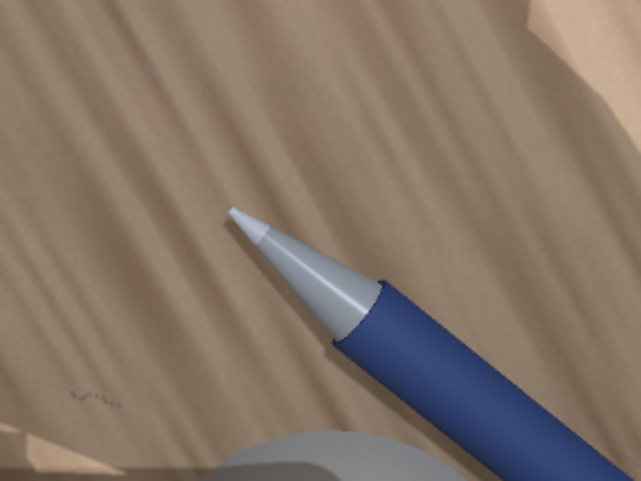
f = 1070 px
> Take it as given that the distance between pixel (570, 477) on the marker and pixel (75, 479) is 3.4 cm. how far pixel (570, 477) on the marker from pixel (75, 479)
3.4 cm.
